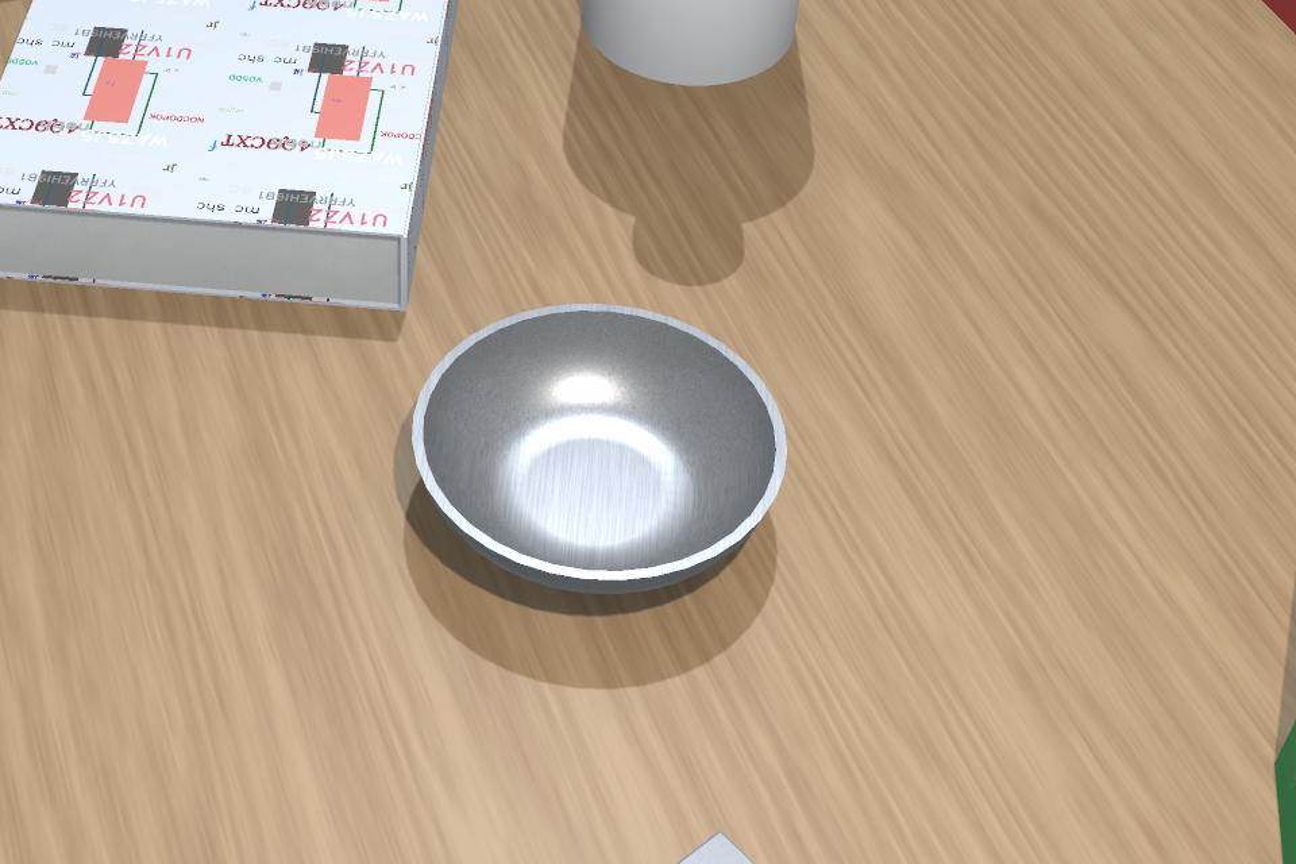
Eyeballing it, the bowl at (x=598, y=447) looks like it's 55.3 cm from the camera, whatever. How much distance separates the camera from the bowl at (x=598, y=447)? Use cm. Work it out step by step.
True size ≈ 10.2 cm
Opposite edges: (413, 448), (786, 448)
Size in the image = 786 − 413 = 373 px
Focal length ≈ 2180 px
Depth = focal length × true size / size in the image = 2180 × 10.2 / 373 = 59.6 cm
